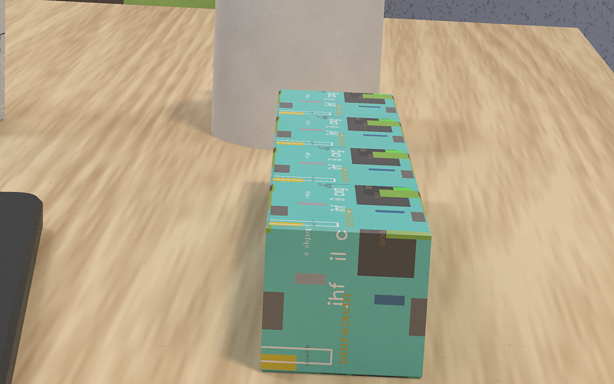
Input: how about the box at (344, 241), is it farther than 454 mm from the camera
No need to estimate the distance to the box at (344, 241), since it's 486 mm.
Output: yes
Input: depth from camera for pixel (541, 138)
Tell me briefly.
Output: Depth: 849 mm.
